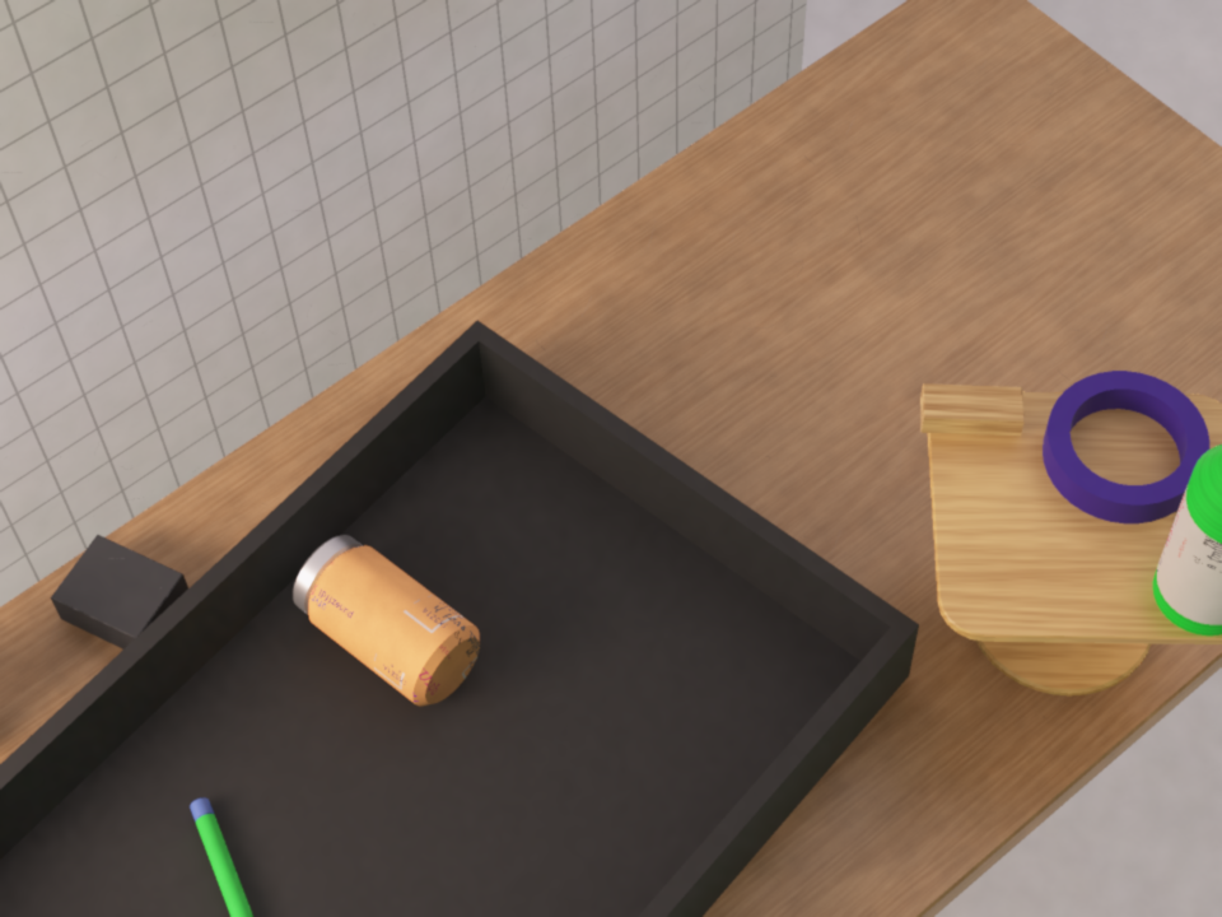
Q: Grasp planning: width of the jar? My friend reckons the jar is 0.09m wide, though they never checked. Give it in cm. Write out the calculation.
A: Depth ≈ 150.1 cm
Opposite edges: (356, 656), (415, 581)
Size in the image = √((415 − 356)² + (656 − 581)²) = 95 px
Focal length ≈ 2190 px
Actual size = depth × size in the image ÷ focal length = 150.1 × 95 ÷ 2190 = 6.5 cm
